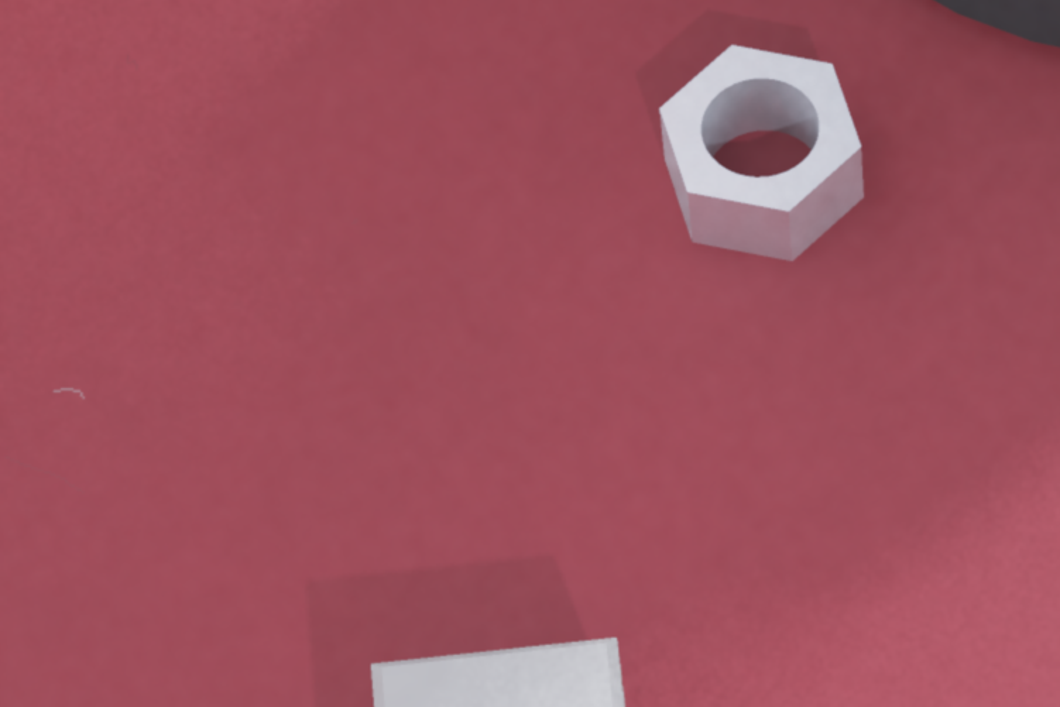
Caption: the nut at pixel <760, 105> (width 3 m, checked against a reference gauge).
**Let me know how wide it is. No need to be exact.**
I think there's been a mix-up: it looks like 3 cm, not 3 m.

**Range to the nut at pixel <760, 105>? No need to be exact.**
~94 cm.

